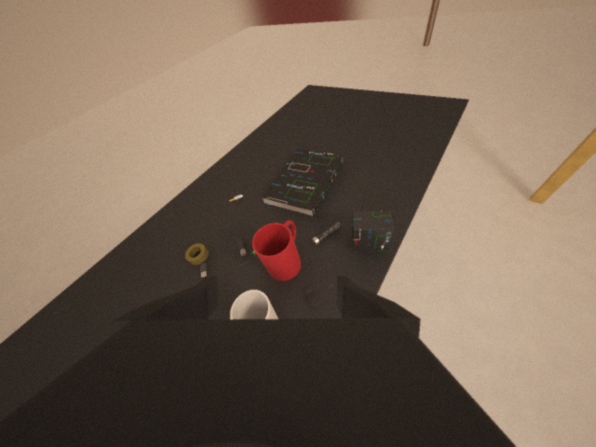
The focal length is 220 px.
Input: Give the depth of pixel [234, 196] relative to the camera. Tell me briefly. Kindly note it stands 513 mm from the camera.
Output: From what you told me, 513 mm.
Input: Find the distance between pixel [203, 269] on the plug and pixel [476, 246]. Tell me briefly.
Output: Straight line: 907 mm.
